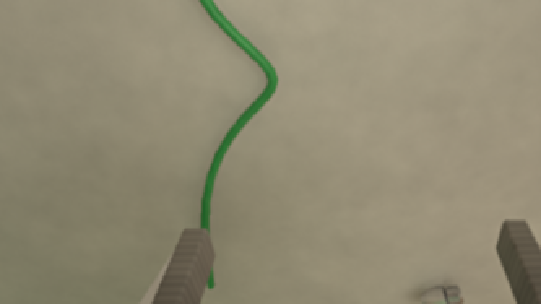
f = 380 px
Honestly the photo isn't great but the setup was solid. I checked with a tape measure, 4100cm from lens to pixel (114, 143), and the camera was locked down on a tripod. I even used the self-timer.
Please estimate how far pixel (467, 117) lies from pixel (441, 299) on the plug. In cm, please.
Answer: 17.4cm.
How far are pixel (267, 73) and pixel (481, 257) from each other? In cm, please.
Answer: 23.6cm.
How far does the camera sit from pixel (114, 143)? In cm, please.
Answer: It looks closer to 27.5cm, so I'd double-check that 4100cm.
